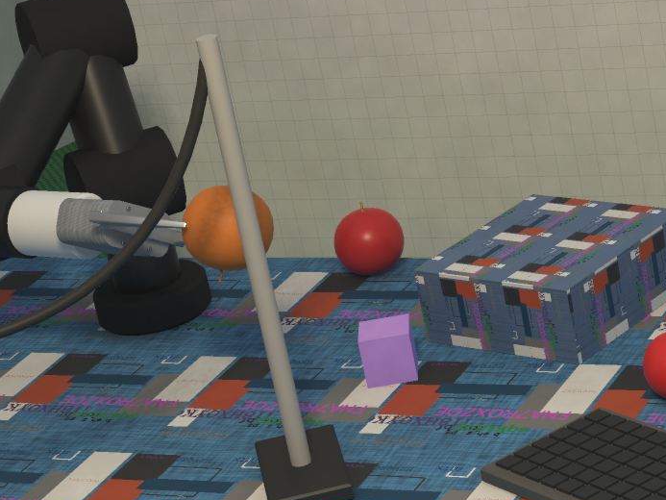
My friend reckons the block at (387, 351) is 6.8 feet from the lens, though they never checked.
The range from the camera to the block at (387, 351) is 7.6 feet.
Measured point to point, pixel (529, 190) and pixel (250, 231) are 2.5 feet apart.
